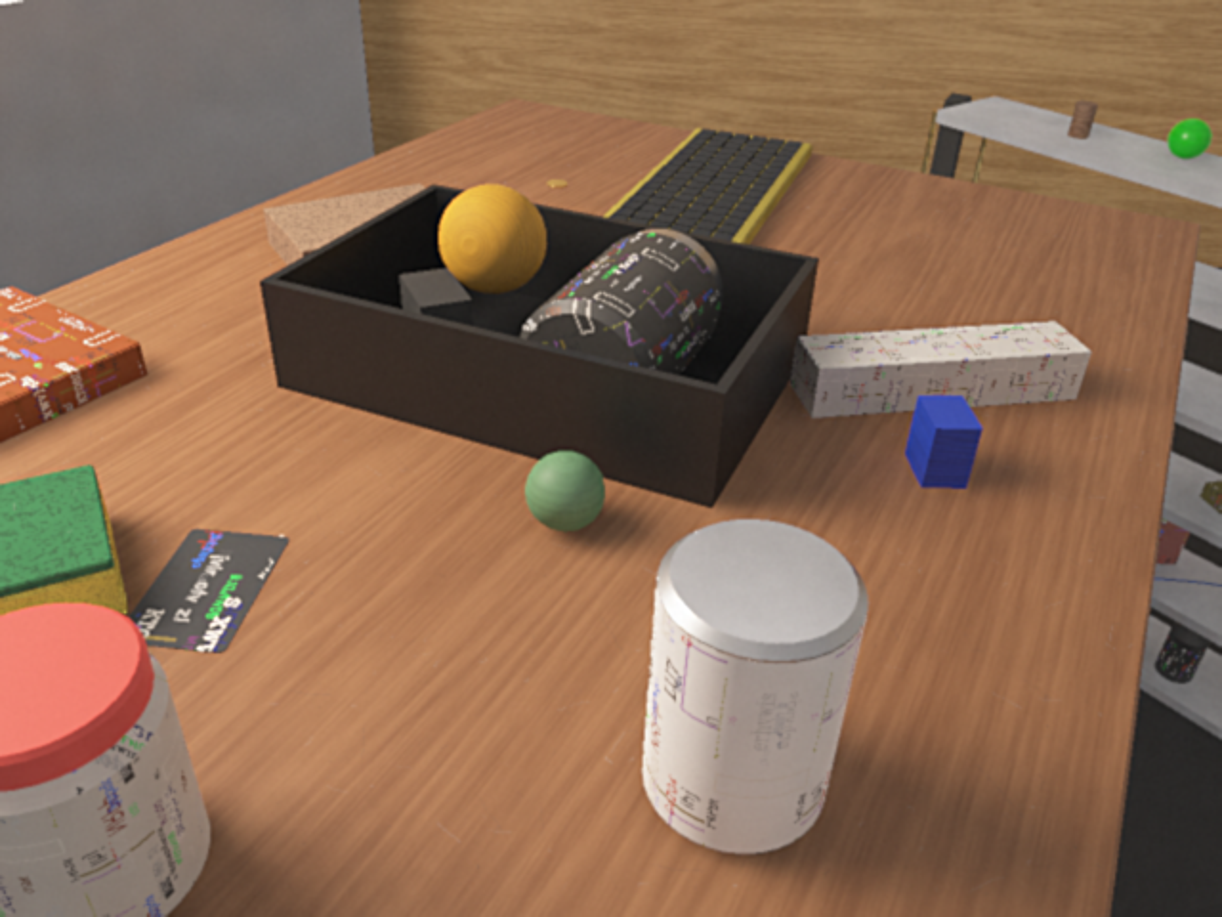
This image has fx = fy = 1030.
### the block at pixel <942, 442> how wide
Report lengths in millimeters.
around 40 mm

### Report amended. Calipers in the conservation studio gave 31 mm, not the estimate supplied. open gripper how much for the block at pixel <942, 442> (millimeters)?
31 mm

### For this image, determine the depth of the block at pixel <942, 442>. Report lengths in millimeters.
around 454 mm

